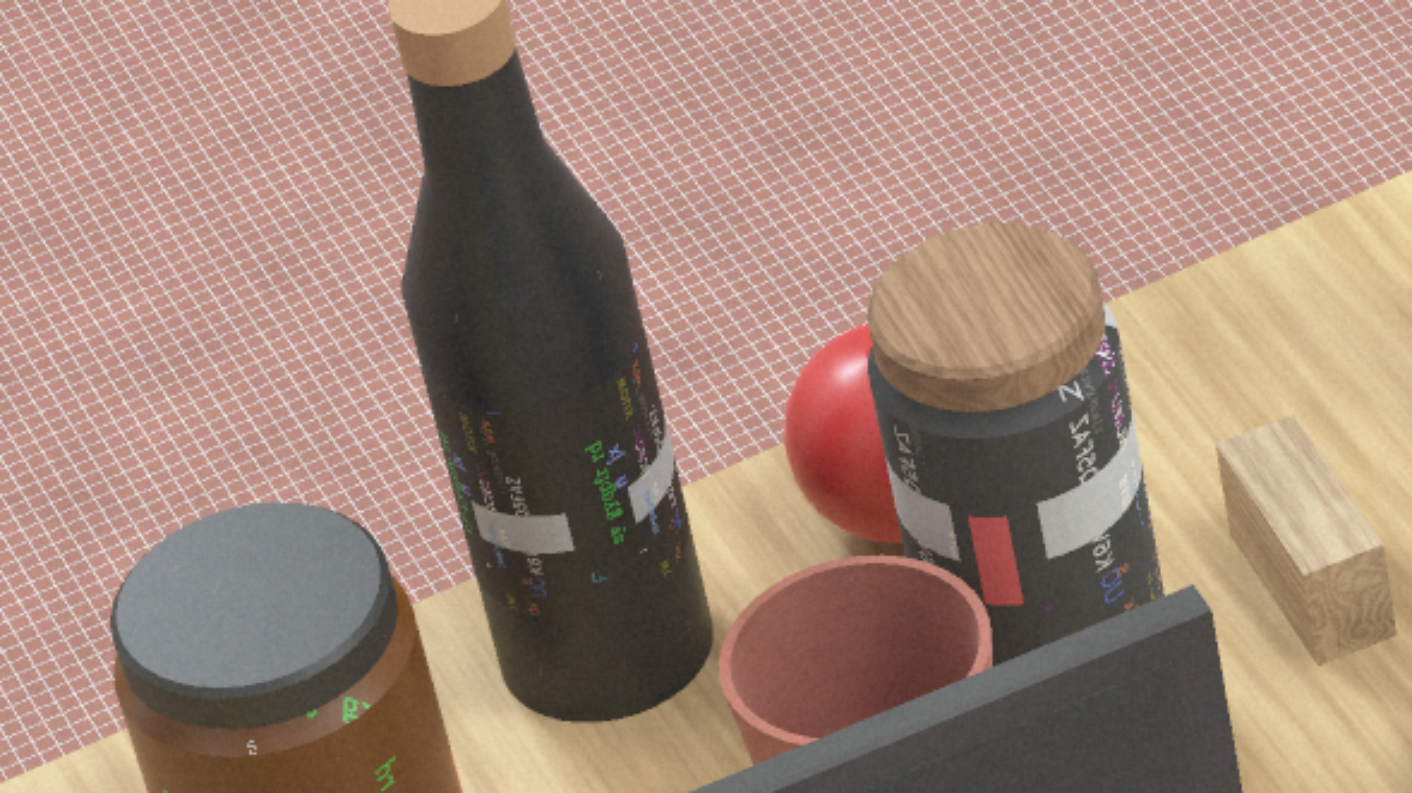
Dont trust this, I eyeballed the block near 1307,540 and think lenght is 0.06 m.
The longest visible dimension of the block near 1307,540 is 0.07 m.
